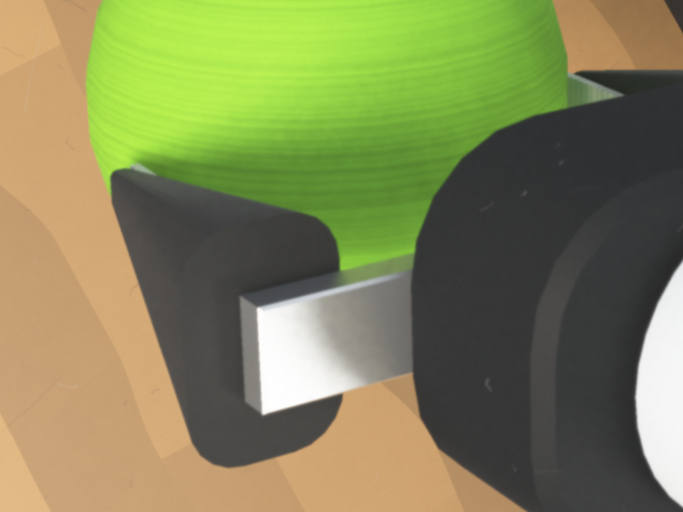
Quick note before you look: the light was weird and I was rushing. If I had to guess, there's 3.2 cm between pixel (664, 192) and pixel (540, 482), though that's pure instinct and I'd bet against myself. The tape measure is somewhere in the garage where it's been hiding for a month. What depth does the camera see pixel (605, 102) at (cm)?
32
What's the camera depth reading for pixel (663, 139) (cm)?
30.5
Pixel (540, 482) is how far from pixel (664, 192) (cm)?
4
